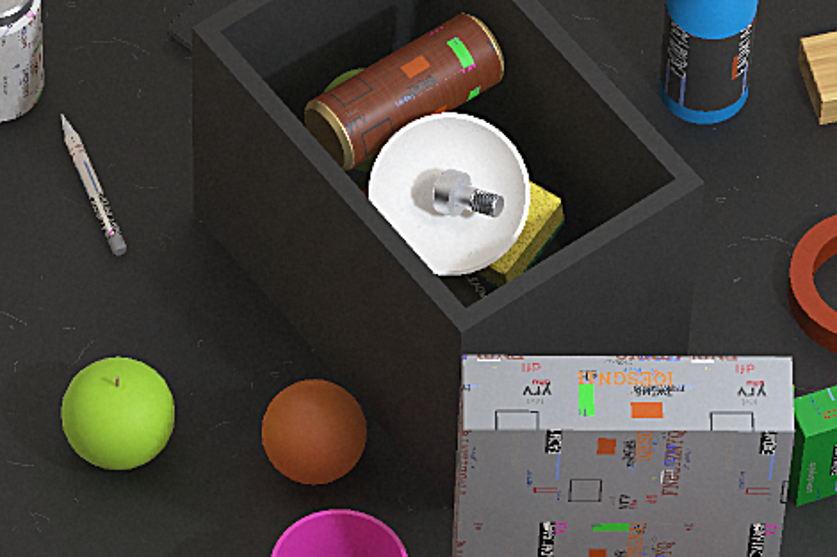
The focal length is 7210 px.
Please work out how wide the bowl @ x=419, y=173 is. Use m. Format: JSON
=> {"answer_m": 0.1}
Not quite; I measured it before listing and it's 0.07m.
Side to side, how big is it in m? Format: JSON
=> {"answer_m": 0.07}
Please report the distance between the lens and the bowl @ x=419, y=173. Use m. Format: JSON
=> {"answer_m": 3.51}
